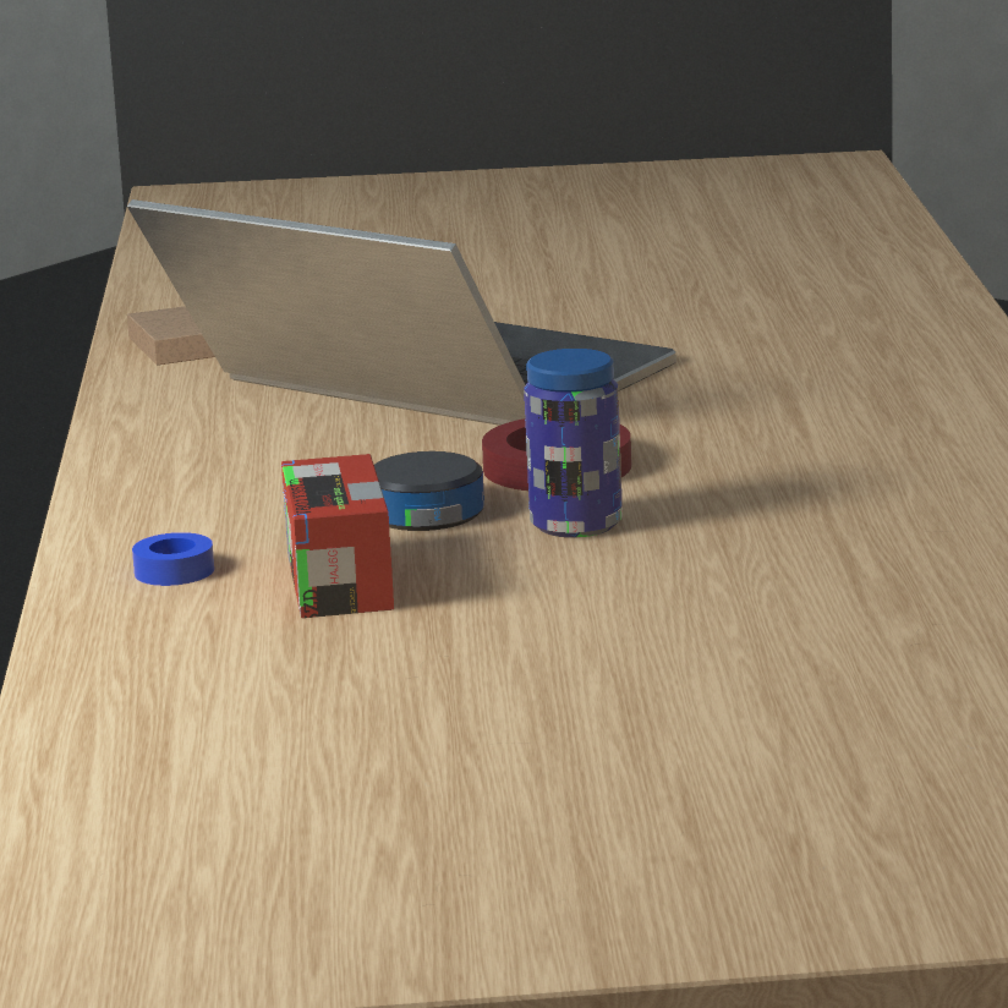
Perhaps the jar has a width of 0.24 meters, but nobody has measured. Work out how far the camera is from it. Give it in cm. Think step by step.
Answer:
Real size ≈ 6.6 cm
Endpoints: (526, 445), (619, 441)
Size in the image = √((619 - 526)² + (445 - 441)²) = 93 px
Focal length ≈ 3130 px
Depth = focal length × real size / size in the image = 3130 × 6.6 / 93 = 222.1 cm
